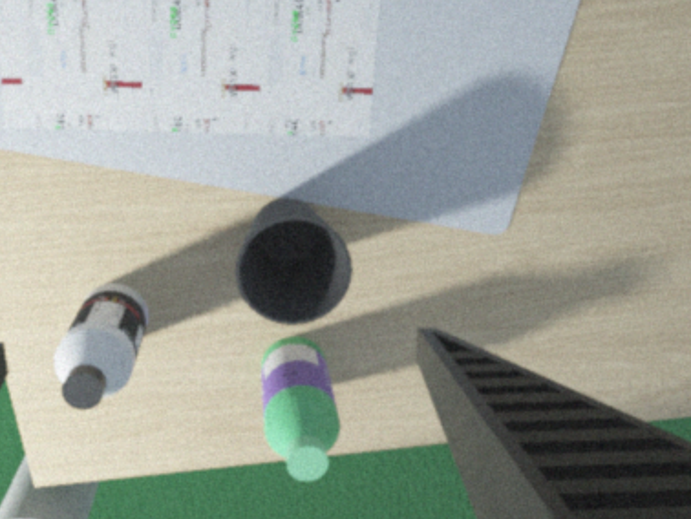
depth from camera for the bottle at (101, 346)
about 476mm

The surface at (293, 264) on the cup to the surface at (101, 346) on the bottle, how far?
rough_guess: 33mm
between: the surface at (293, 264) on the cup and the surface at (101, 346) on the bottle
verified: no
about 175mm

